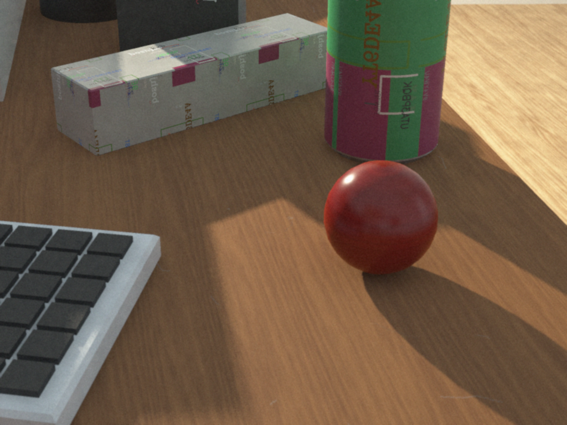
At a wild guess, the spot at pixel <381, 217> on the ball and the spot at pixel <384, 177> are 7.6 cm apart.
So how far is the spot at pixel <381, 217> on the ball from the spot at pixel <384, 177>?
1.8 cm

